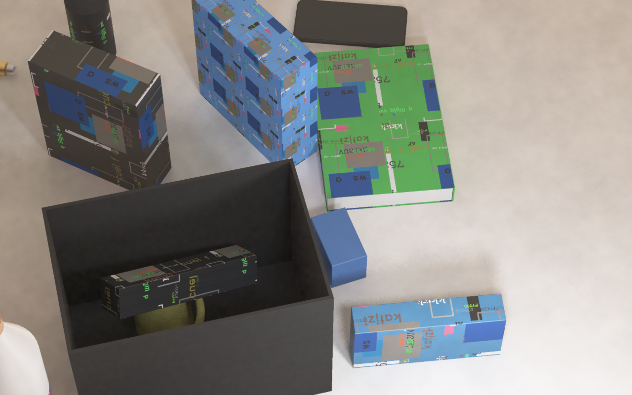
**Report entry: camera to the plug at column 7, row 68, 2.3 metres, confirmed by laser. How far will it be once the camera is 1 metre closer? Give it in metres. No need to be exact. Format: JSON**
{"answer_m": 1.3}

